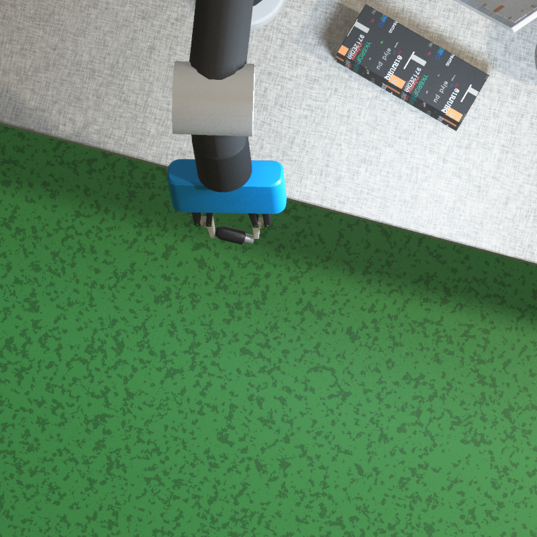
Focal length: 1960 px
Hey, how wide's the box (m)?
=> Around 0.09m
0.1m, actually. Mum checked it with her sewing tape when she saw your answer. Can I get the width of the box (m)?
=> 0.1m
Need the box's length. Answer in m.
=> Around 0.22m
